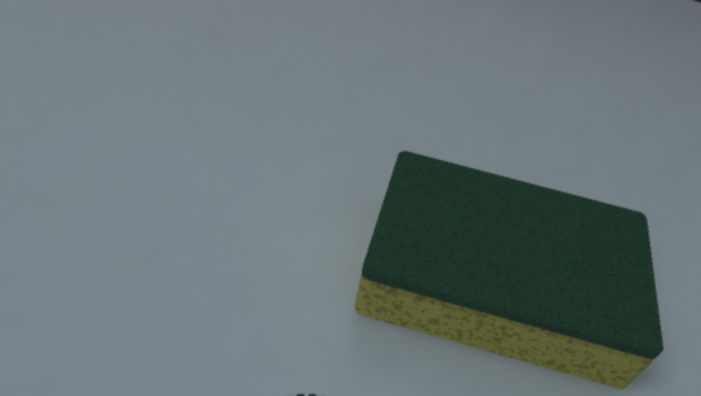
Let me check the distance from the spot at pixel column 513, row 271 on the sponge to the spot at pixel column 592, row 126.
Roughly 0.159m in a straight line.
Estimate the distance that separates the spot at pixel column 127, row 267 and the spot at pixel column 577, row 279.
It comes to 0.173m.
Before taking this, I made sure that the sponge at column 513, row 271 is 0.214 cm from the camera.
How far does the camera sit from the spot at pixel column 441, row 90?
0.341m or so.
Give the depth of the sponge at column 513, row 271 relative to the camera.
I think there's been a mix-up: it looks like 0.214m, not 0.214 cm.
